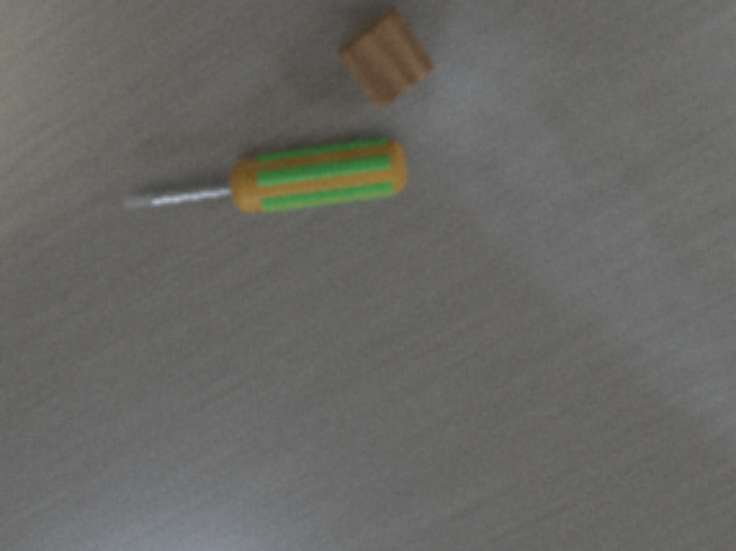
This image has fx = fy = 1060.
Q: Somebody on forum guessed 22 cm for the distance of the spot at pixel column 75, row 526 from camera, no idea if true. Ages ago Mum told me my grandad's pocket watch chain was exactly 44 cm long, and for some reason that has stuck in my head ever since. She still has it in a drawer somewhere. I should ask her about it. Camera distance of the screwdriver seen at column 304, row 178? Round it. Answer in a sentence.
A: The camera sees the screwdriver seen at column 304, row 178 at a depth of 36 cm.
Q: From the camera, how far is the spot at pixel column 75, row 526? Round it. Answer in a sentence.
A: Seen from the camera, the spot at pixel column 75, row 526 lies at a depth of 42 cm.
